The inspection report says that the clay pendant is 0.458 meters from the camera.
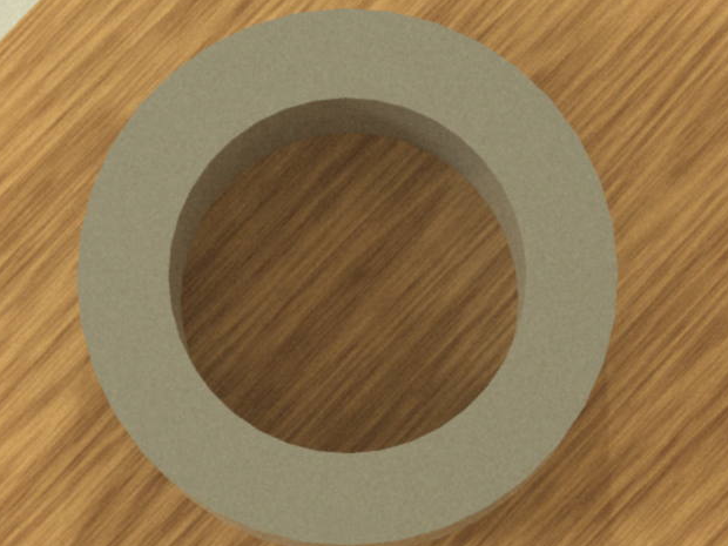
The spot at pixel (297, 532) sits 0.774 meters from the camera.
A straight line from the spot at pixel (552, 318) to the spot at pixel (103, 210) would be 0.098 meters long.
